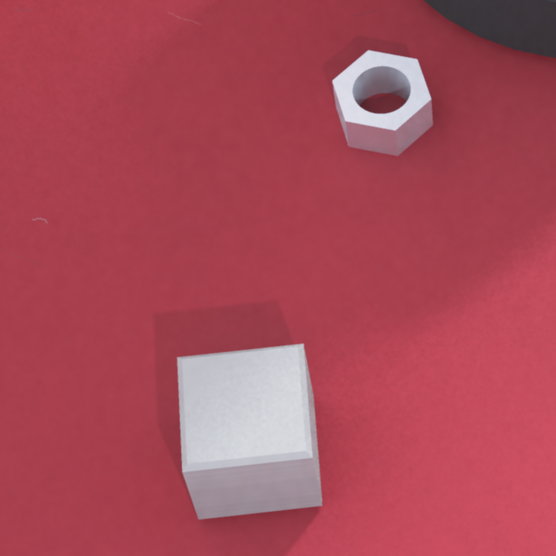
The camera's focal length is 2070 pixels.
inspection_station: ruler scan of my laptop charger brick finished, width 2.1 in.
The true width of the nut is 1 in.
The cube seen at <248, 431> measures 1.3 in across.
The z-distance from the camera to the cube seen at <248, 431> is 20.6 in.
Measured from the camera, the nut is 23.9 in away.
